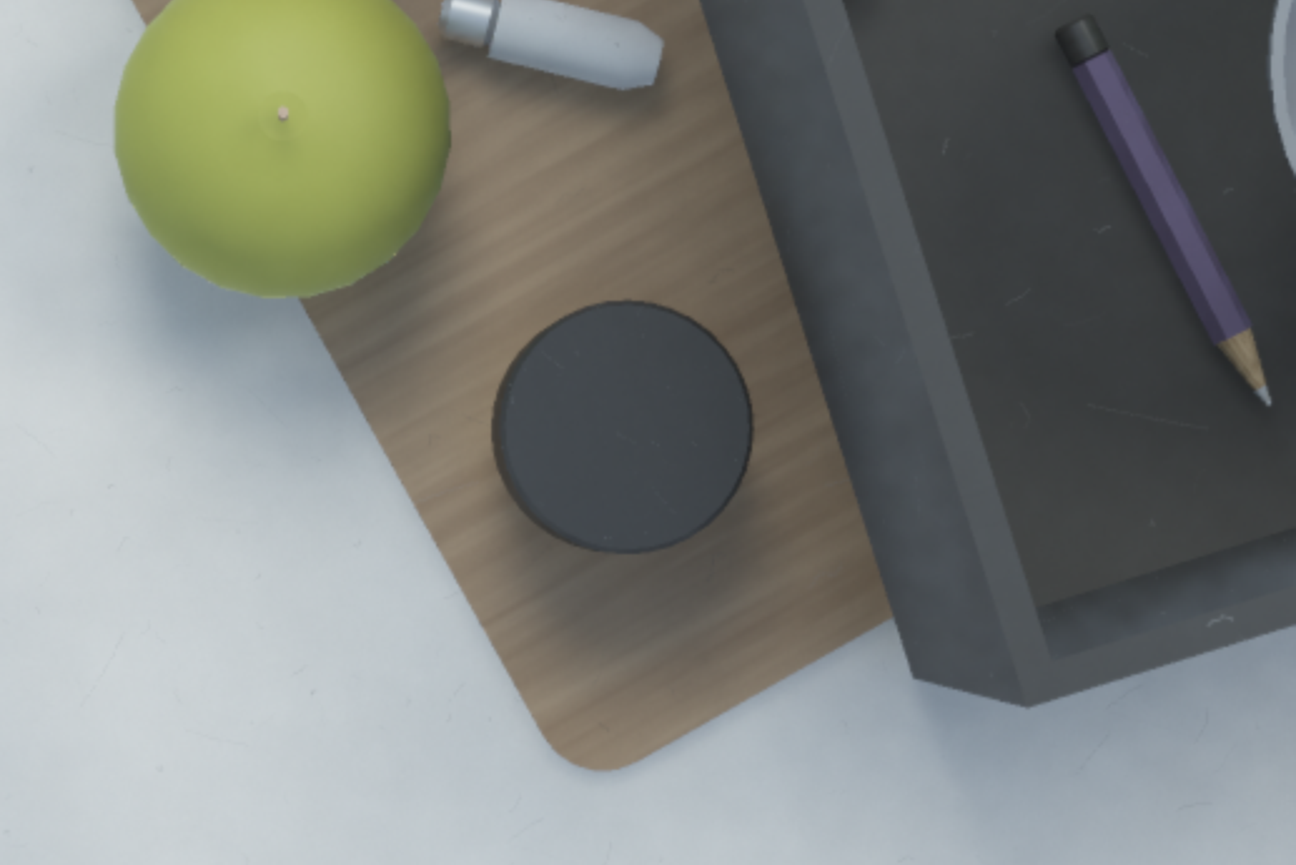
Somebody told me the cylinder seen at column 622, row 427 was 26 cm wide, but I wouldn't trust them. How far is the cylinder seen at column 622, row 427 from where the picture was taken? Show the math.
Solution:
Actual span ≈ 6.3 cm
Opposite edges: (492, 427), (753, 427)
Span in the image = 753 − 492 = 261 px
Focal length ≈ 4540 px
Distance = focal length × actual span ÷ span in the image = 4540 × 6.3 ÷ 261 = 109.6 cm
